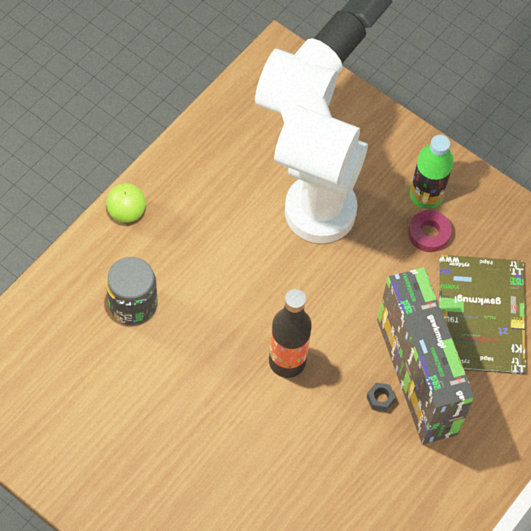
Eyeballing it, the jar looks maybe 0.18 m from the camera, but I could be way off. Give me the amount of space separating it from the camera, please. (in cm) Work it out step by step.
True span ≈ 7.8 cm
Edge pixels: (107, 293), (156, 287)
Span in the image = √((156 − 107)² + (293 − 287)²) = 49 px
Focal length ≈ 1490 px
Distance from the camera = focal length × true span ÷ span in the image = 1490 × 7.8 ÷ 49 = 237.2 cm
